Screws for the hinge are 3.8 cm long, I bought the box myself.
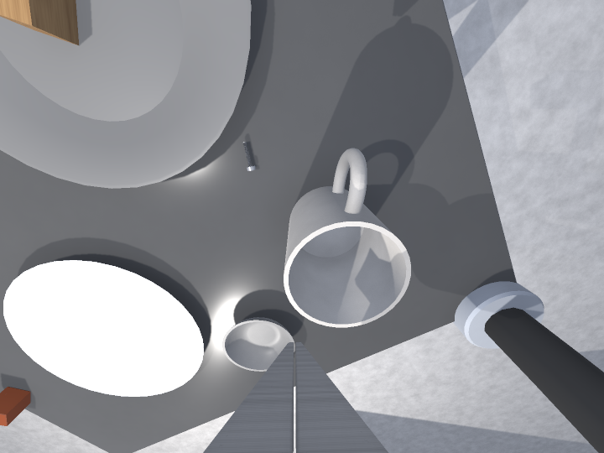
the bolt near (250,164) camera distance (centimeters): 19
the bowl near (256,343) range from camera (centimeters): 27.7
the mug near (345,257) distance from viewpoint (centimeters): 22
